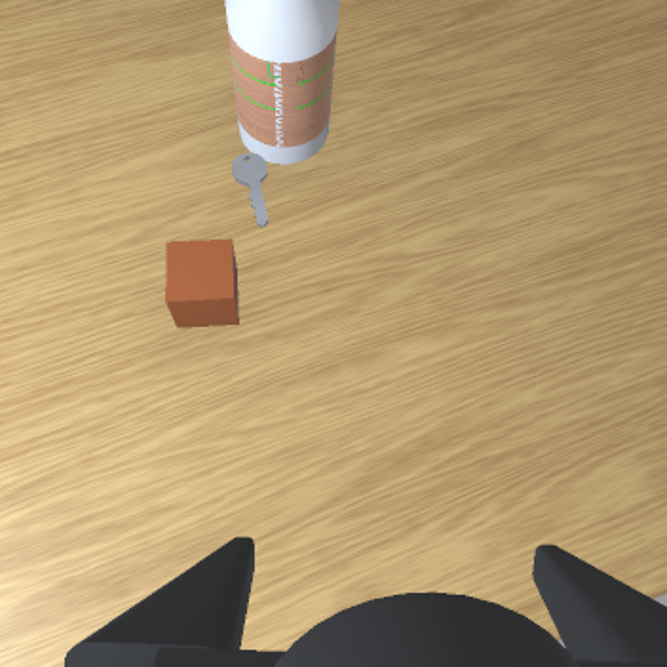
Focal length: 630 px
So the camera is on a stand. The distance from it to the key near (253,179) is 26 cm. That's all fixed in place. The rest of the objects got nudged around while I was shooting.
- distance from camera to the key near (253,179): 26 cm
